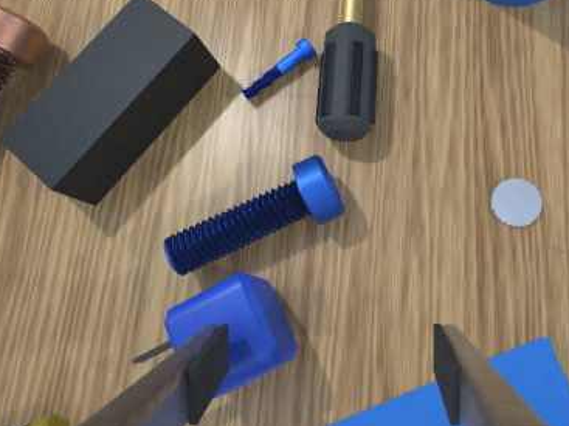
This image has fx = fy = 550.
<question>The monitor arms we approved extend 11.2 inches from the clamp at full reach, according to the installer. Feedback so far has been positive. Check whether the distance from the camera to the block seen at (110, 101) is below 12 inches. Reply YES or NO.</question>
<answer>YES.</answer>
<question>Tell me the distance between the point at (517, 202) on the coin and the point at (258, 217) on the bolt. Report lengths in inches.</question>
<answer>3.8 inches.</answer>
